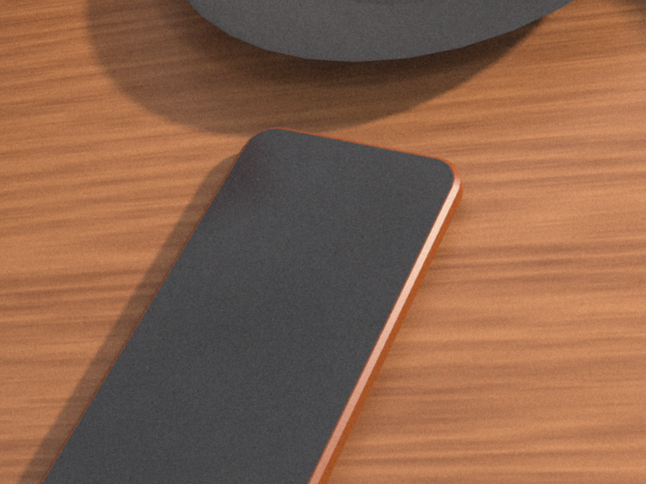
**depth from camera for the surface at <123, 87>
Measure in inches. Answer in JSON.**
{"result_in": 16.7}

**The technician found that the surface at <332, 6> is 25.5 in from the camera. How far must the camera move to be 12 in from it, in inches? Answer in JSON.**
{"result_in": 13.5}

